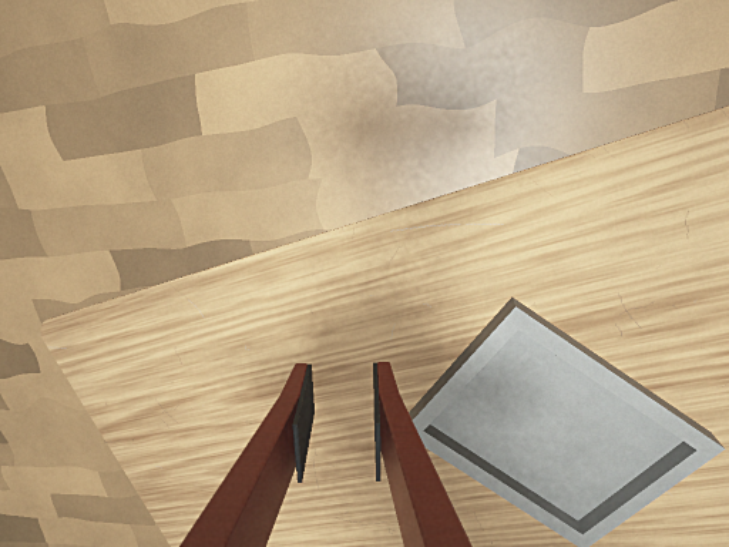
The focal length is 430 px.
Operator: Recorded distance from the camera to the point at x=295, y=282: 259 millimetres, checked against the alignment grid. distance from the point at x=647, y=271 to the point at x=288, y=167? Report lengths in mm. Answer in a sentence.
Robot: It comes to 197 millimetres.
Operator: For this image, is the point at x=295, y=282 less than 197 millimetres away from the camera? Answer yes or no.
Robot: no
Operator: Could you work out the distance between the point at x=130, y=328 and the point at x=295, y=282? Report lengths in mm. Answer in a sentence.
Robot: It comes to 126 millimetres.
